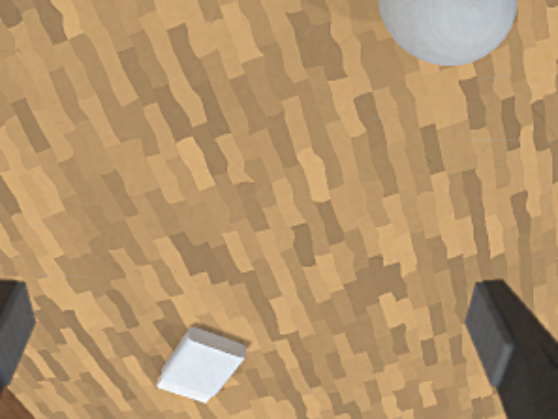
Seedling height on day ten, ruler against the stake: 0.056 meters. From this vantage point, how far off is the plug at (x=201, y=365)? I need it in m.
about 0.34 meters
